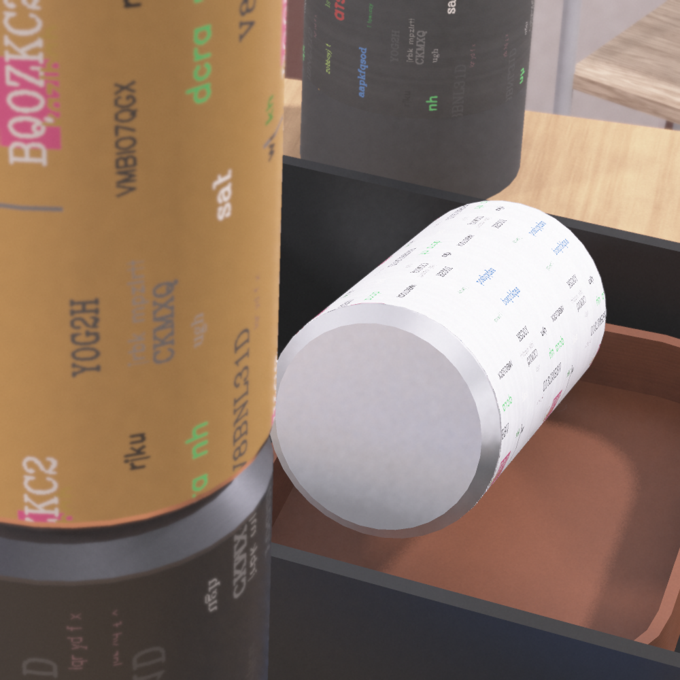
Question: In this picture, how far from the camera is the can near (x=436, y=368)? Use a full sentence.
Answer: The z-distance from the camera to the can near (x=436, y=368) is 0.63 m.

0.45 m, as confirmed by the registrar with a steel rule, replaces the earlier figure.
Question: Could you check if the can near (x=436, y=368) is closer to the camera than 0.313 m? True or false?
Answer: False

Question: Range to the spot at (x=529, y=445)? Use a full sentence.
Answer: The spot at (x=529, y=445) has a depth from the camera of 0.53 m.

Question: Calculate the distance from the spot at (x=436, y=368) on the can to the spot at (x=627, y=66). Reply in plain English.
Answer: Straight-line distance, the spot at (x=436, y=368) on the can to the spot at (x=627, y=66): 0.996 m.

